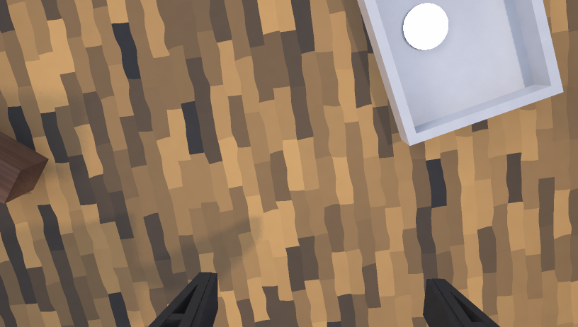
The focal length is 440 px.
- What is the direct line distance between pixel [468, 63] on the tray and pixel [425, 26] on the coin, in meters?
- ~0.034 m.
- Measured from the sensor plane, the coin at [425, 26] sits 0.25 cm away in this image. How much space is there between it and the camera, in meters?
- Roughly 0.248 m. The 0.25 cm figure must have the wrong number or unit.
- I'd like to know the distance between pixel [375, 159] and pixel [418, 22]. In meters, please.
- ~0.083 m.
